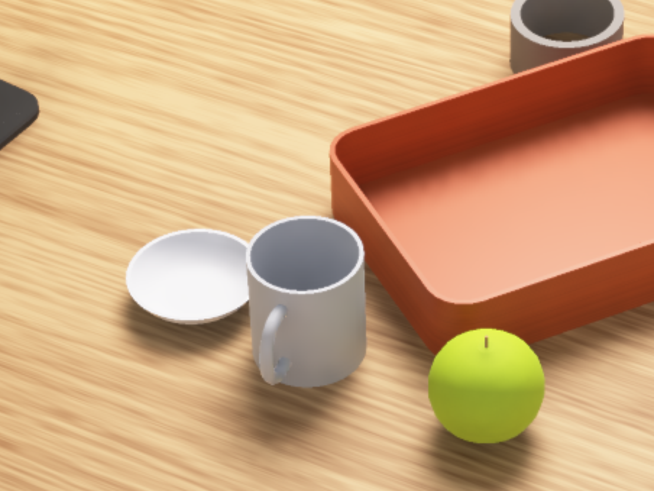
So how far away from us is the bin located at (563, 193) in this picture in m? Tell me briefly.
2.25m from the camera.
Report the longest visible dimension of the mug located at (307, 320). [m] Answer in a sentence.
I'd put the mug located at (307, 320) at 0.13m.
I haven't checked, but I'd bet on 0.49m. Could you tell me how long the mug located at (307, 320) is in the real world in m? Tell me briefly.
0.13m.
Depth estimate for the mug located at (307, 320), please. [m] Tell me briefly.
Estimated at 2.08m.
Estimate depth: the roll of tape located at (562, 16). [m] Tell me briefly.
Around 2.39m.
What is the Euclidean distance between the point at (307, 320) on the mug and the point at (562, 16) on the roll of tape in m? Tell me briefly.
Estimated: 0.47m.
